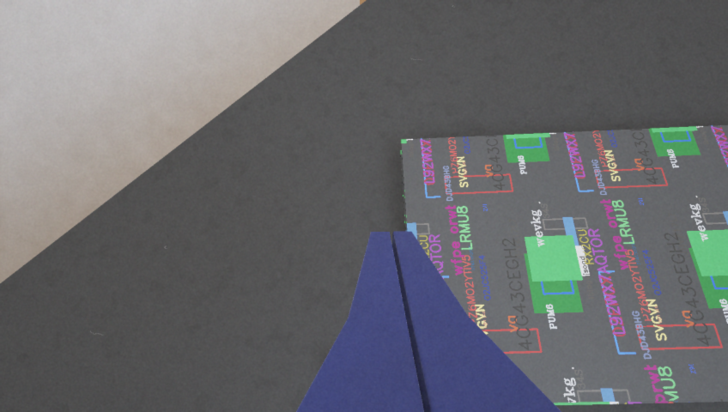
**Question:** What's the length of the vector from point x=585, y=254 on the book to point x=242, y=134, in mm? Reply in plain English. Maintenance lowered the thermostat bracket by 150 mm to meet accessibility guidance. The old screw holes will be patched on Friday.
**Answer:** It comes to 193 mm.

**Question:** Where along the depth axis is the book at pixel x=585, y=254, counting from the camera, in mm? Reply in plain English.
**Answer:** About 185 mm.

